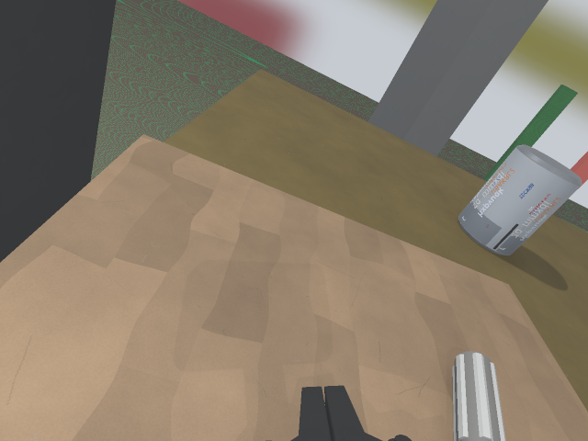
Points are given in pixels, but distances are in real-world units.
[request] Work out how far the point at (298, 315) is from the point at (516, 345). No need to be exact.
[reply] 0.19 metres
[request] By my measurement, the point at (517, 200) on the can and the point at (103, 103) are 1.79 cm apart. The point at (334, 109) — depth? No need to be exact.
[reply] 0.63 metres
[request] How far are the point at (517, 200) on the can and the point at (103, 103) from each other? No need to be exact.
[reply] Roughly 1.79 metres. The 1.79 cm figure must have the wrong number or unit.
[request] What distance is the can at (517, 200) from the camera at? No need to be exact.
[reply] 0.39 metres
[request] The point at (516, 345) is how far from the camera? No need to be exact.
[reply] 0.29 metres
